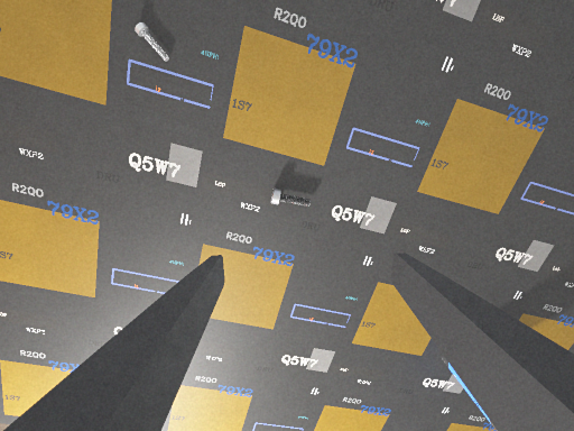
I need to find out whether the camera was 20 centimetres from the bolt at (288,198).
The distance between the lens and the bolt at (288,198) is 23.6 centimetres.
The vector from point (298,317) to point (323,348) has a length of 5.8 centimetres.
